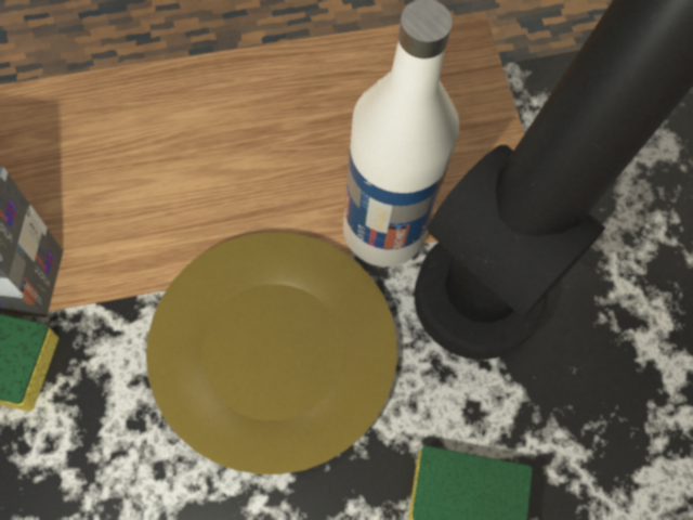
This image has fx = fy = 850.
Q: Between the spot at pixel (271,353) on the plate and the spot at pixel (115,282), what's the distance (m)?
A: 0.153
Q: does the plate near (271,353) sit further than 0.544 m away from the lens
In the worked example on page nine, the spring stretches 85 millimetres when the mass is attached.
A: Yes
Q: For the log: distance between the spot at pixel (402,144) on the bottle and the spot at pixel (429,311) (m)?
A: 0.186
